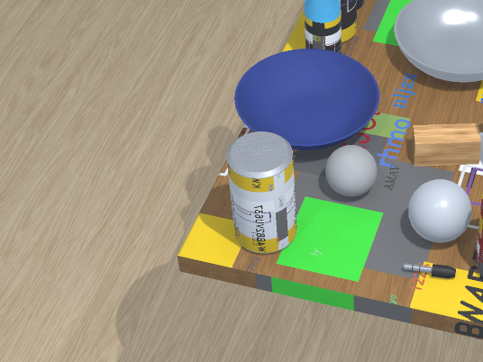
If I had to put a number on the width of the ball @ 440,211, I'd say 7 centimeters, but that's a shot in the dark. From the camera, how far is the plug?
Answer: 124 centimeters
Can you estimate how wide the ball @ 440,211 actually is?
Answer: 6 centimeters
